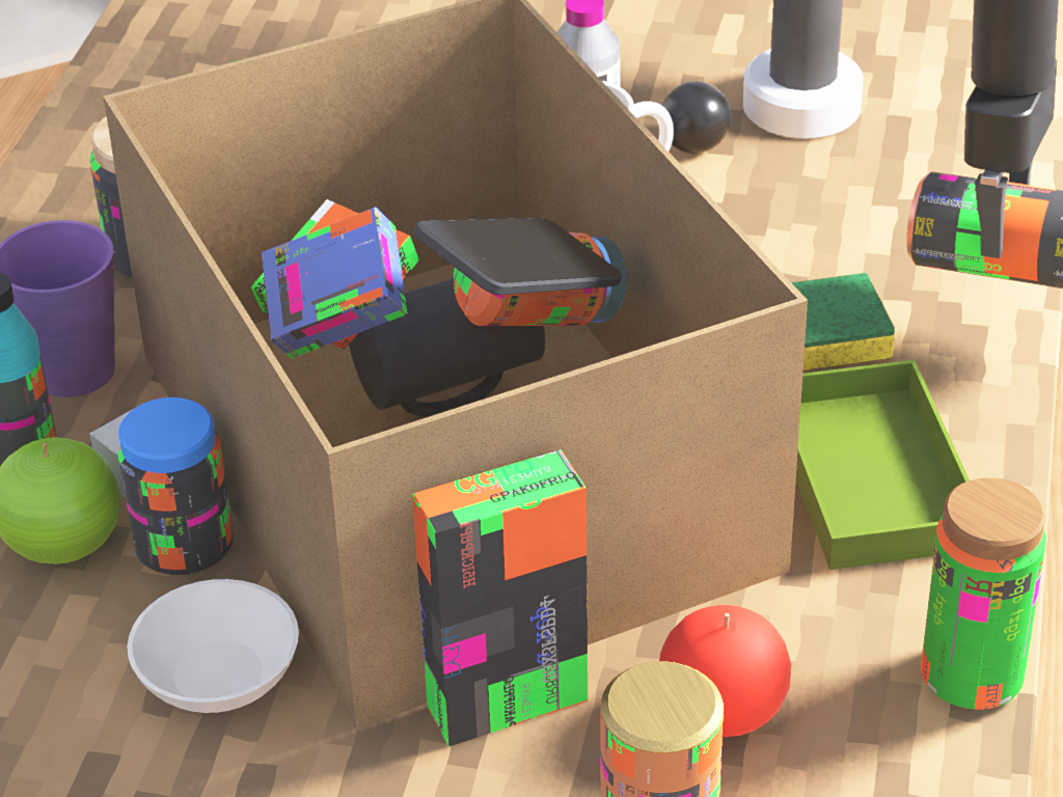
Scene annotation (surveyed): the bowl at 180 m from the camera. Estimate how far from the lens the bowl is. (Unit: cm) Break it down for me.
180 m can't be right, so I'll go by the picture.
Physical size ≈ 10.2 cm
Opposite edges: (128, 646), (296, 646)
Size in pixels = 296 - 128 = 168 px
Focal length ≈ 2400 px
Distance from the camera = focal length · physical size / size in pixels = 2400 · 10.2 / 168 = 145.7 cm
